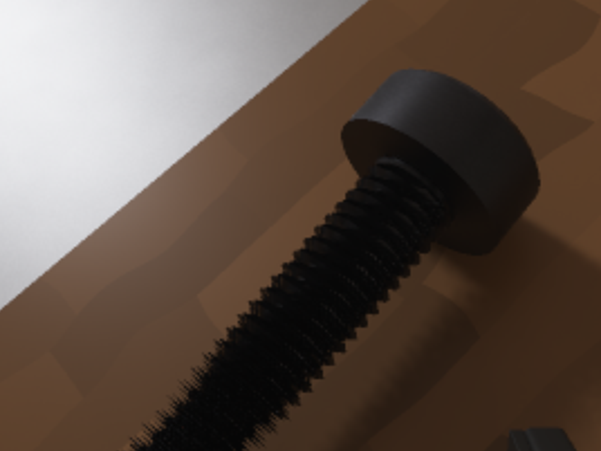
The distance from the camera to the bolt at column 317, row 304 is 0.15 m.
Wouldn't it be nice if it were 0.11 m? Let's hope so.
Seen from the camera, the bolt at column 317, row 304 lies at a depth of 0.15 m.
